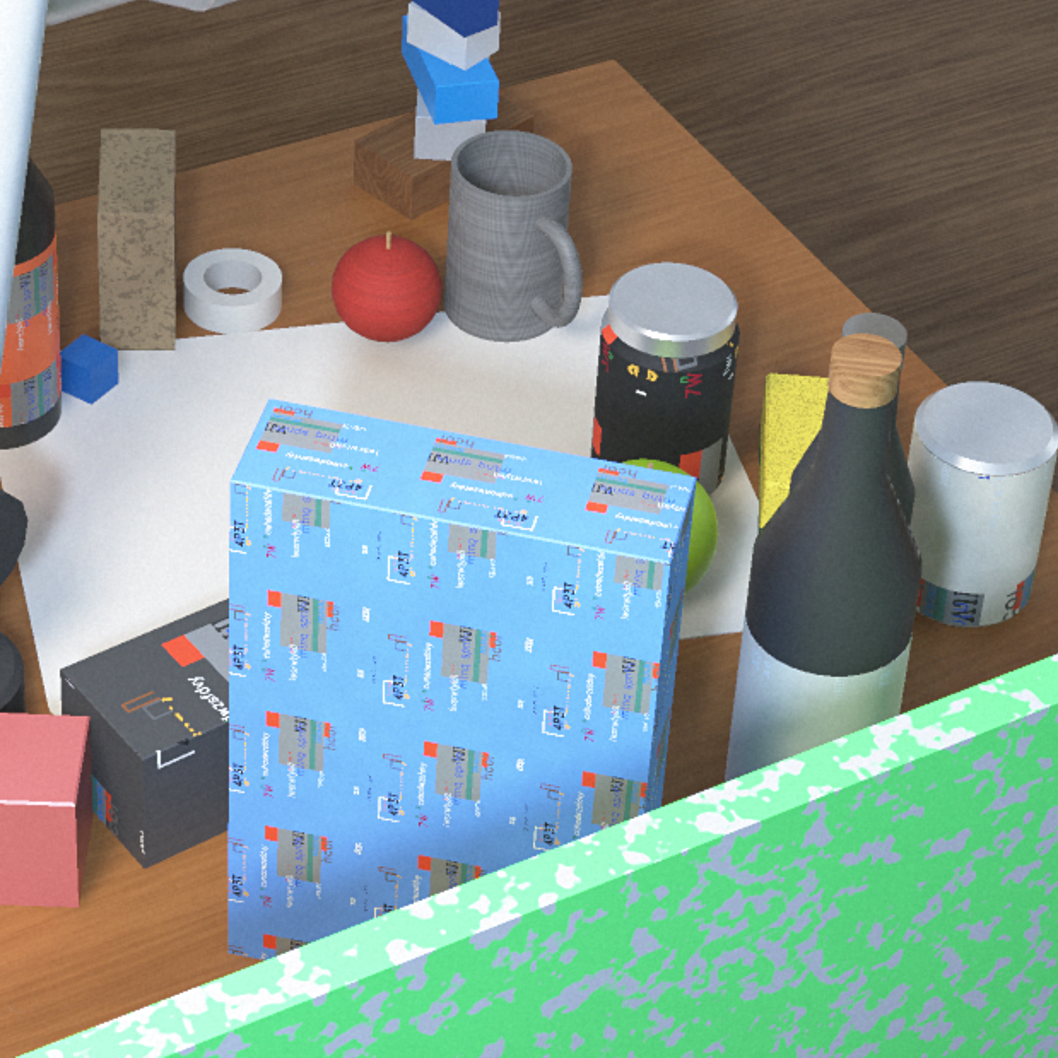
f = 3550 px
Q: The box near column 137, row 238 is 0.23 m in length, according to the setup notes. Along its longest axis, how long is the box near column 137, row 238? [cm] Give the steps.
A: True size = 23.0 cm (your figure)
No estimate is needed, so the answer is 23.0 cm.
